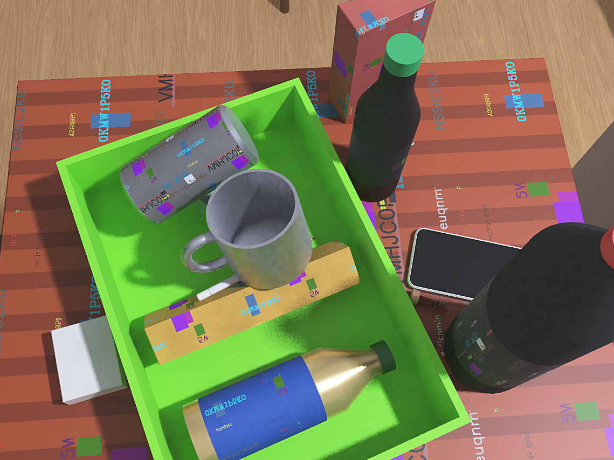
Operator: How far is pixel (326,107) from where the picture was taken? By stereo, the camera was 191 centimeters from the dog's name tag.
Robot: Around 76.8 centimeters.
